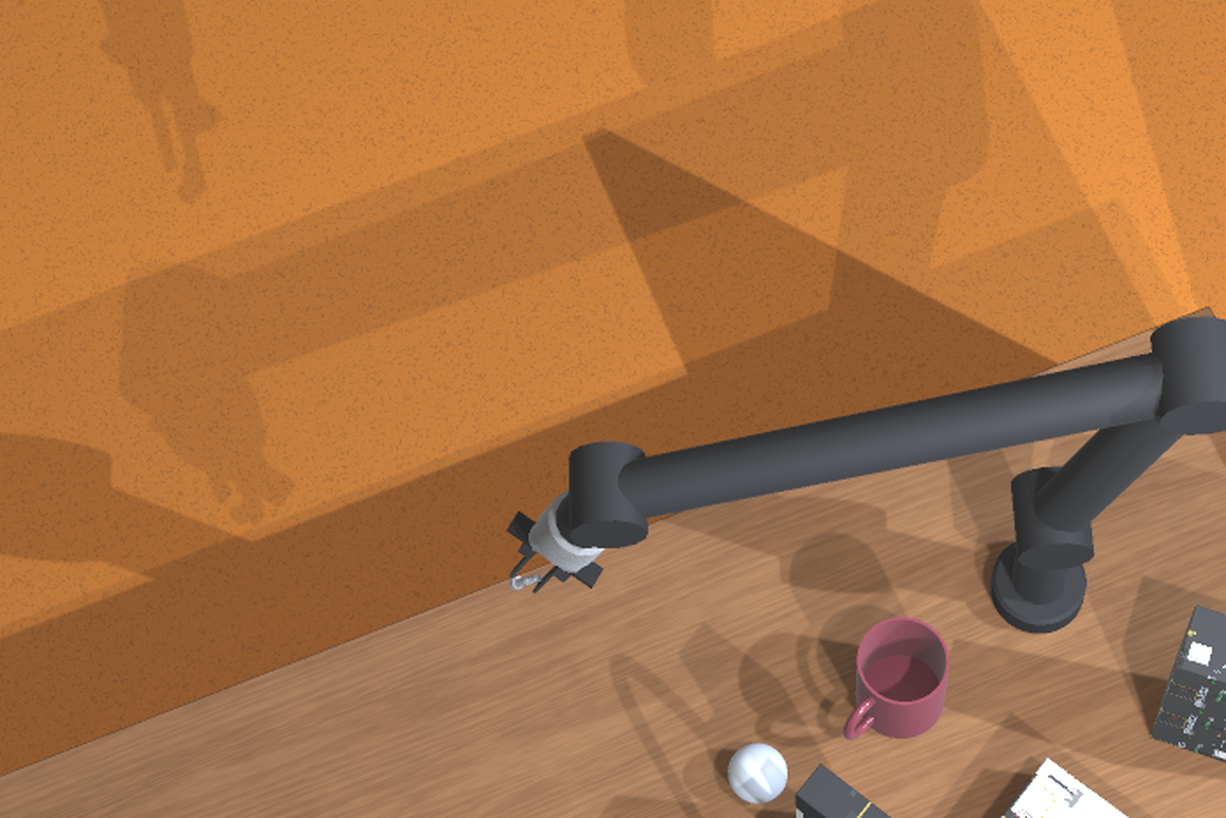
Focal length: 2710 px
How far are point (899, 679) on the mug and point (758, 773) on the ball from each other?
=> ~0.18 meters.
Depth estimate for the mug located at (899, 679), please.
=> ~2.64 meters.
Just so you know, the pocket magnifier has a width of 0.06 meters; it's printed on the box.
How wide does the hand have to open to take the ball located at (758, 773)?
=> ~0.05 meters.
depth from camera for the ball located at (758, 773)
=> ~2.56 meters.
